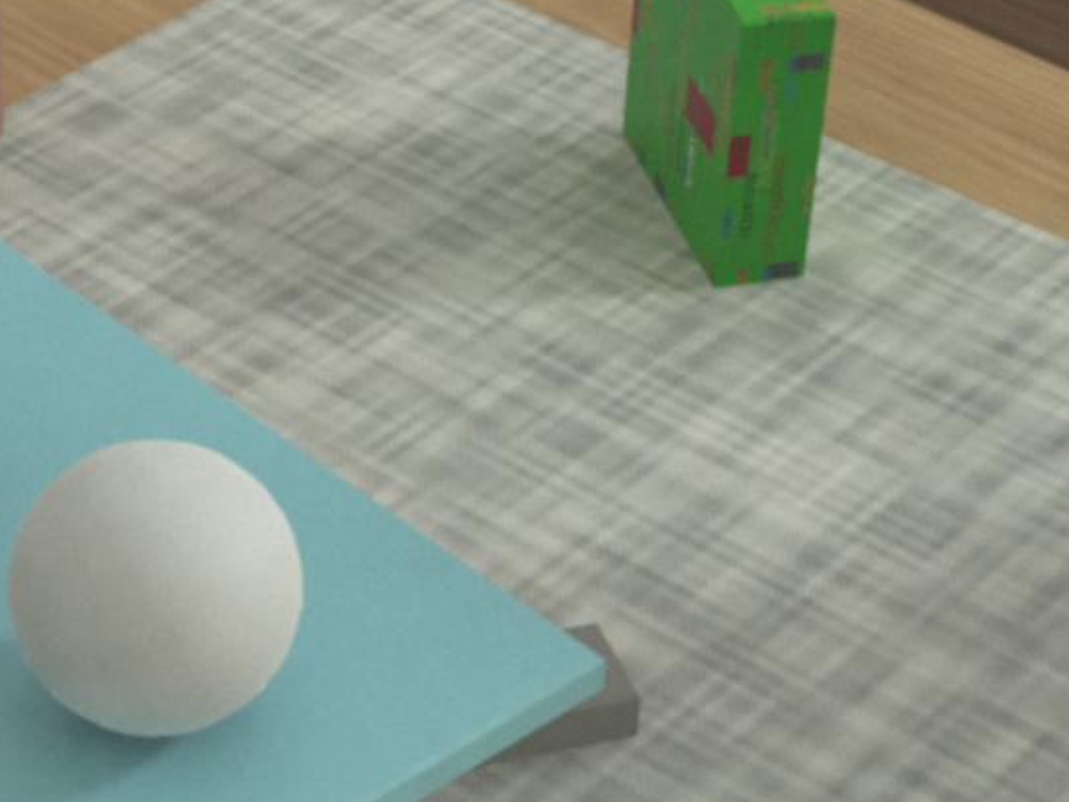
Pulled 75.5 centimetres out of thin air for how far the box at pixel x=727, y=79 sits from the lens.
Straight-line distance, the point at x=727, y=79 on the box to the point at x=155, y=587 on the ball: 38.1 centimetres.
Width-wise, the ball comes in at 4.6 centimetres.
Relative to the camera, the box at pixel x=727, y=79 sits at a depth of 84.8 centimetres.
